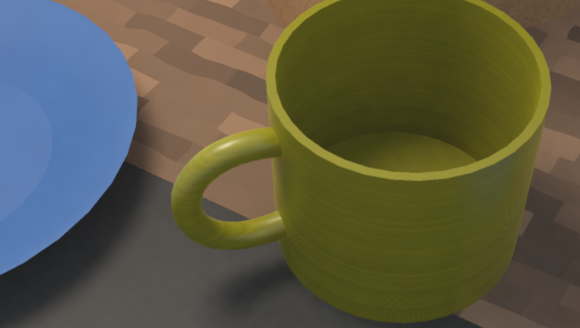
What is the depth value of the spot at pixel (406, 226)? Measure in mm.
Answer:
299 millimeters
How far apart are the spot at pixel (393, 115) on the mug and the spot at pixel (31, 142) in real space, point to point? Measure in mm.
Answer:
146 millimeters
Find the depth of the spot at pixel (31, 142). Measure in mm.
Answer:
397 millimeters
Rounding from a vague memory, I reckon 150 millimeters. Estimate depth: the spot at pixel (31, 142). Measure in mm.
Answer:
397 millimeters
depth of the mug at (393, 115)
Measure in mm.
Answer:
387 millimeters
